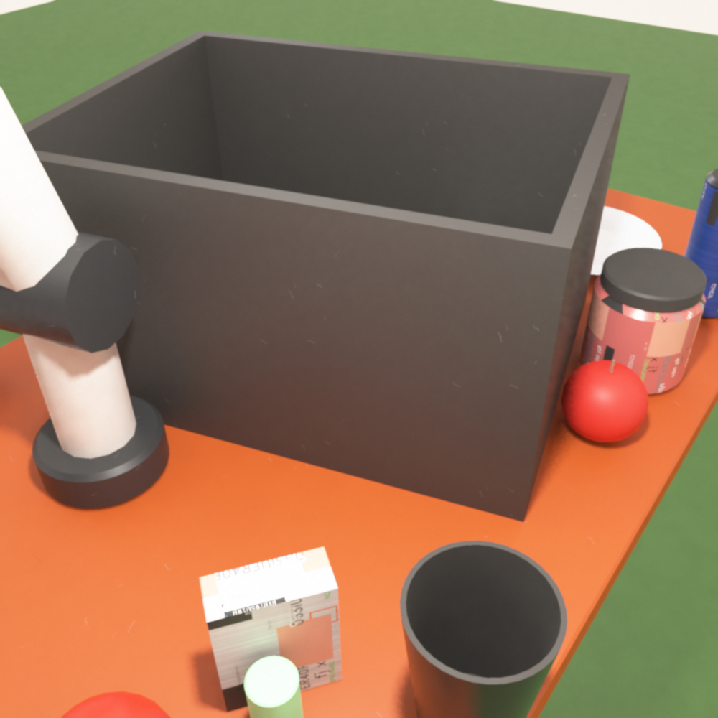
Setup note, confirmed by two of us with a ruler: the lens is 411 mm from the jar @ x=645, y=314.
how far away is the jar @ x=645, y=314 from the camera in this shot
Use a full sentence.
The jar @ x=645, y=314 sits 411 mm from the camera.
